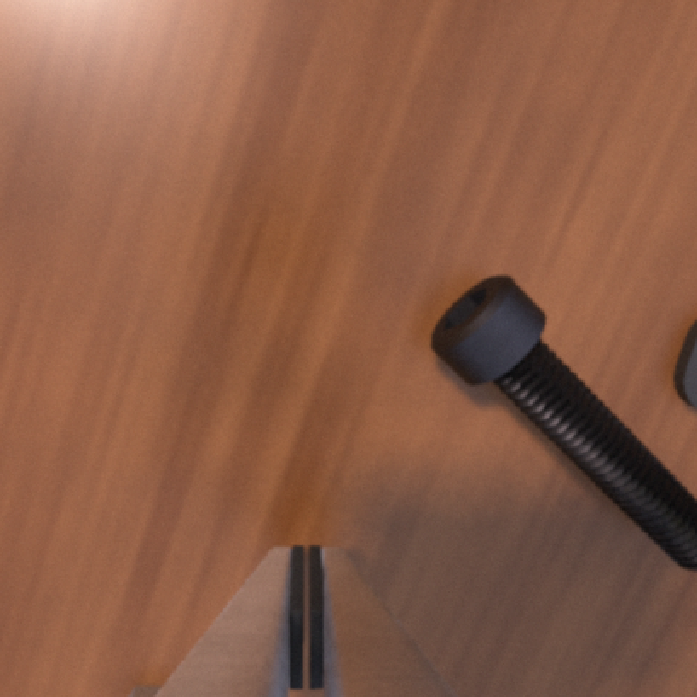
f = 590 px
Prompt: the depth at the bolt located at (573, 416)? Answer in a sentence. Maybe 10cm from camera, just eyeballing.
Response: The camera is separated from the bolt located at (573, 416) by 10.8cm.

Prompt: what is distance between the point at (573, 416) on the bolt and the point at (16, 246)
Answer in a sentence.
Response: The 3D distance between the point at (573, 416) on the bolt and the point at (16, 246) comes to 10.5cm.

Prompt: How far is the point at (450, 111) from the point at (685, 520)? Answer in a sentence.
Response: Going straight from the point at (450, 111) to the point at (685, 520) covers 8.8cm.

